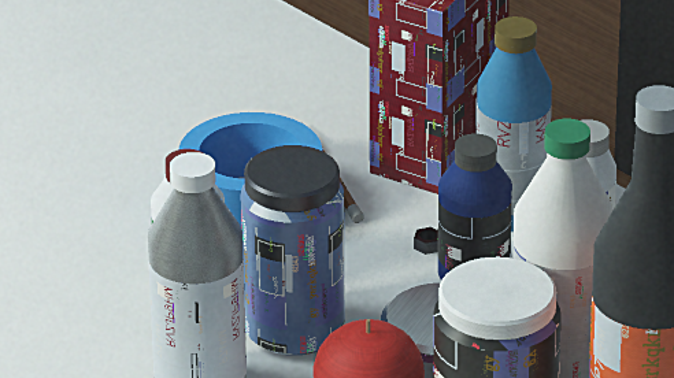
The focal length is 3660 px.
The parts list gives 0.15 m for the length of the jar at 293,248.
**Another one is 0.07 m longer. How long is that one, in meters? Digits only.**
0.22

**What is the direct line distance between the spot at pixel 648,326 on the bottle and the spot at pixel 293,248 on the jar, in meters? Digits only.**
0.3

